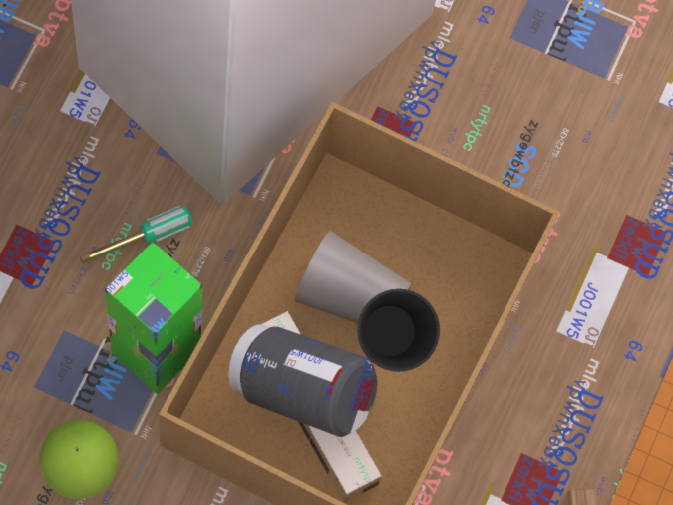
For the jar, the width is 8 centimeters.
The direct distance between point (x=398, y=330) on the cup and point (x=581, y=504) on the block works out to 26 centimeters.
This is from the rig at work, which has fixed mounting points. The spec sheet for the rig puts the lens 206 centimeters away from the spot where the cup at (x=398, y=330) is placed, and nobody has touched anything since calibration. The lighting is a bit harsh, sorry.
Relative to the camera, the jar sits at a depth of 197 centimeters.
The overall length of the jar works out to 15 centimeters.
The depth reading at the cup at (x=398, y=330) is 206 centimeters.
